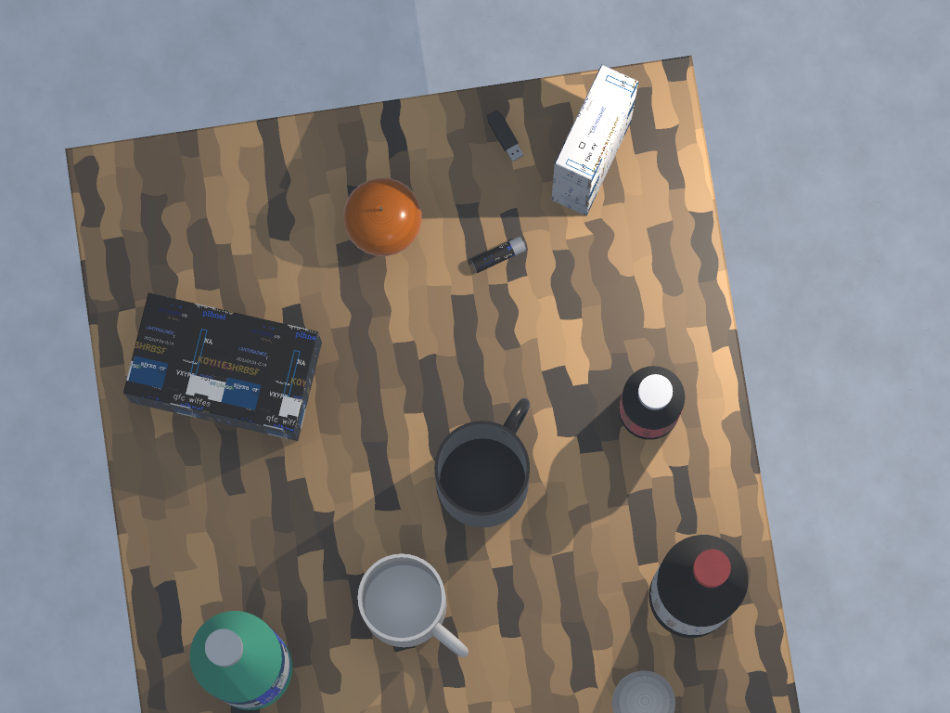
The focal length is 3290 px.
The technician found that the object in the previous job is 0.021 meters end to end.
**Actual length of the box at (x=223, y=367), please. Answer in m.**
approximately 0.16 meters

